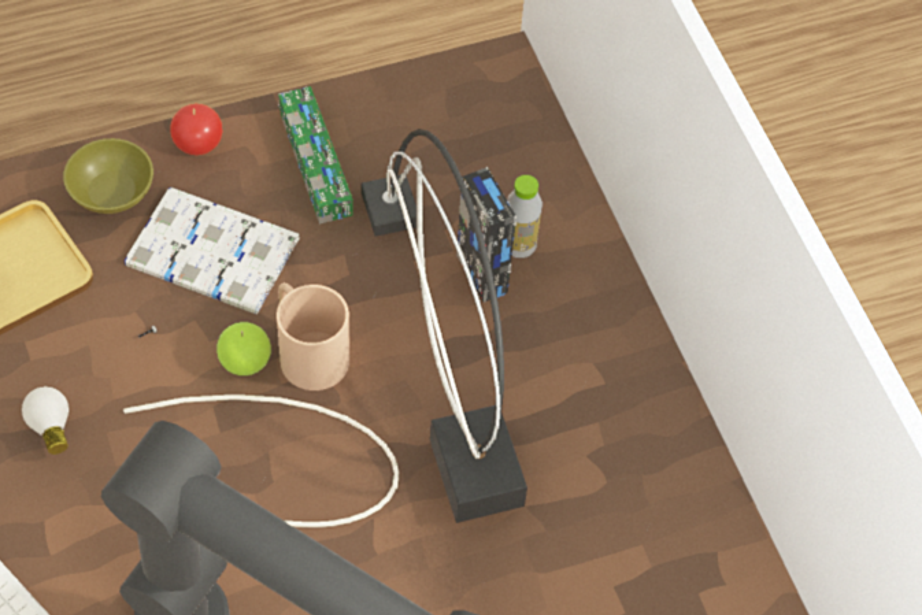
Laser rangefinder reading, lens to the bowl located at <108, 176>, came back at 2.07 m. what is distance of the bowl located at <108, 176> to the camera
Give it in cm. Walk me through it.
Depth = 207.0 cm (your figure)
No estimate is needed, so the answer is 207.0 cm.
